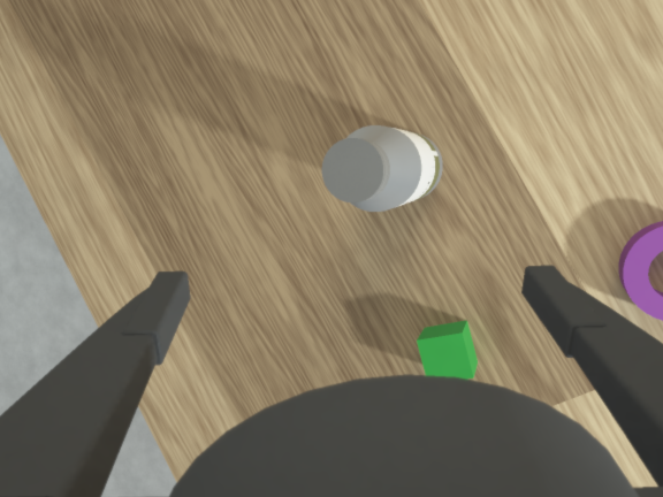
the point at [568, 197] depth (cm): 35.2
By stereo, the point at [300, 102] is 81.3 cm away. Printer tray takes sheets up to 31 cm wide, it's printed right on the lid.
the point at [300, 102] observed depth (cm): 81.3
